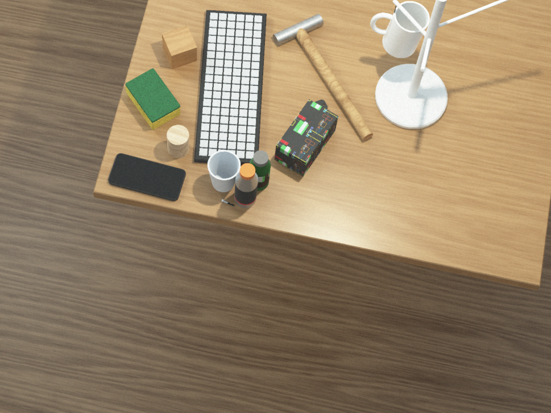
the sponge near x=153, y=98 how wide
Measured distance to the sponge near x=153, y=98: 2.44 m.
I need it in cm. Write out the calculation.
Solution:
Distance ≈ 244.0 cm (your figure)
Opposite edges: (138, 109), (167, 88)
Size in the image = √((167 − 138)² + (109 − 88)²) = 36 px
Focal length ≈ 1310 px
Physical size = distance × size in the image / focal length = 244.0 × 36 / 1310 = 6.7 cm
